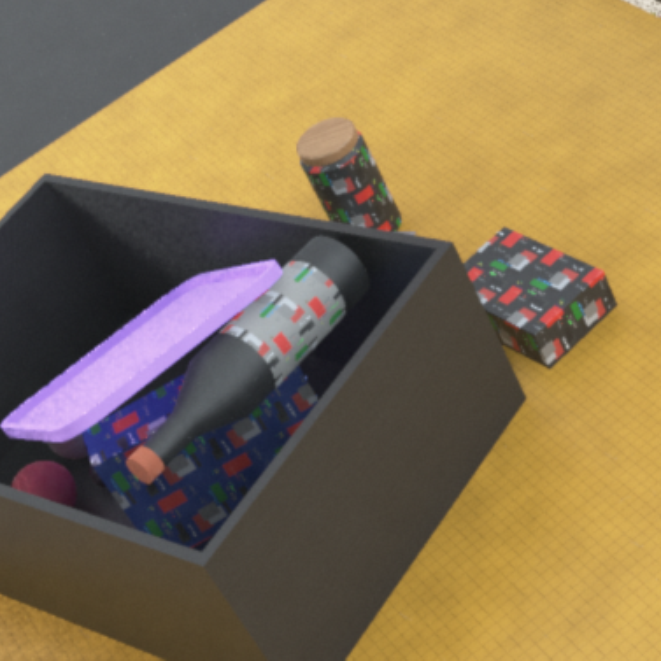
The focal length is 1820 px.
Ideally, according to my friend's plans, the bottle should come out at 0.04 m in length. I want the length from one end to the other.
~0.31 m
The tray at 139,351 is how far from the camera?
~1.85 m
